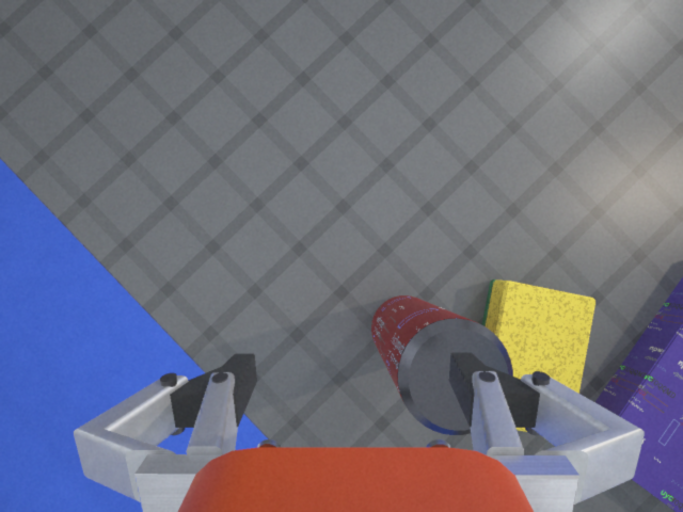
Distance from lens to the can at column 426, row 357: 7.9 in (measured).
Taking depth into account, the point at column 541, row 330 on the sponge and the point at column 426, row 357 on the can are 7.5 in apart.
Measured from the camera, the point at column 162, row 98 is 14.6 in away.
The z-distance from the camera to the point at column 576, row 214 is 14.7 in.
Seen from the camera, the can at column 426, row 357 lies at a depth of 7.9 in.
